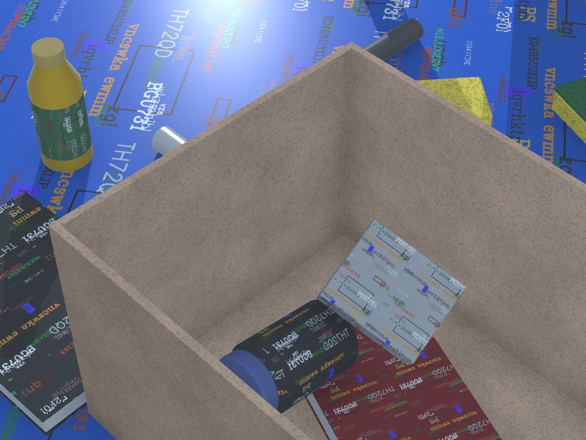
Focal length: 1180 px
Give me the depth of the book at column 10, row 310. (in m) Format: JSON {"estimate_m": 1.024}
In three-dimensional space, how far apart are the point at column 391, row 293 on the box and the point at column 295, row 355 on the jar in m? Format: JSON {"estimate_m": 0.09}
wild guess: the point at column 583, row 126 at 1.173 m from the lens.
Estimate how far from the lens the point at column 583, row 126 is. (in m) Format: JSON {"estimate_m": 1.192}
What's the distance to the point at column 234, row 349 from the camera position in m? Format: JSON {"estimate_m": 0.909}
